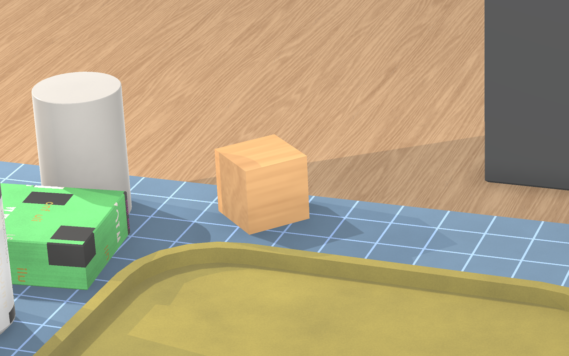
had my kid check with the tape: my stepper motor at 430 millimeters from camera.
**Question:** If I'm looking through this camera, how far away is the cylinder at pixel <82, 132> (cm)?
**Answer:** 104.8

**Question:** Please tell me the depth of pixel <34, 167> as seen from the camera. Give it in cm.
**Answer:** 115.9

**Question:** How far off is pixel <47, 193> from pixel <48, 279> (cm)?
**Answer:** 6.9

